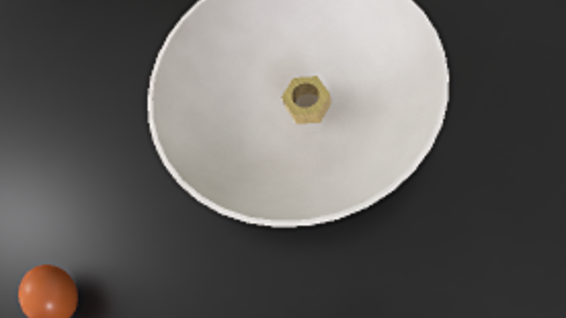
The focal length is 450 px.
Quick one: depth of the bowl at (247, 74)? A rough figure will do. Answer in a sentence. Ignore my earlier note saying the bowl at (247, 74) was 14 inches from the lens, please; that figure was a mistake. The camera is separated from the bowl at (247, 74) by 12 inches.
